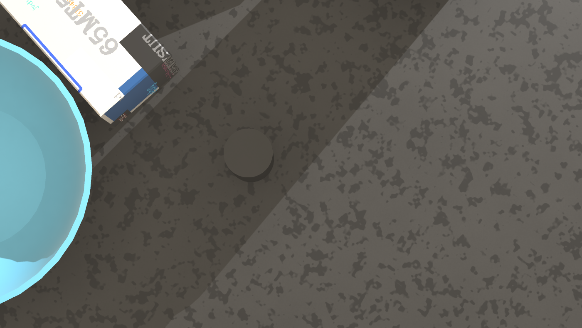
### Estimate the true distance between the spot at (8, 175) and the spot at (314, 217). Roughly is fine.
16 centimetres

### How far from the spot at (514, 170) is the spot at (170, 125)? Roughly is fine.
18 centimetres

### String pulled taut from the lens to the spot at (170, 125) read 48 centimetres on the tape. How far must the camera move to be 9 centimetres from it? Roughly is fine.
39 centimetres

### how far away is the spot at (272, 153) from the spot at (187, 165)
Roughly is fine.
5 centimetres

